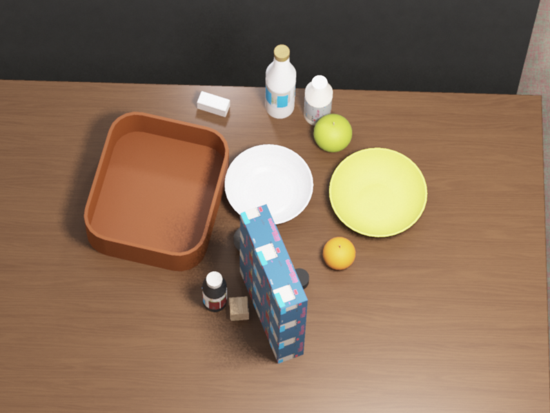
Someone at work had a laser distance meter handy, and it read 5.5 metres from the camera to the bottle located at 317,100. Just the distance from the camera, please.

The depth is 5.5 metres.

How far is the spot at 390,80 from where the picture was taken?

It's 6.29 metres away.

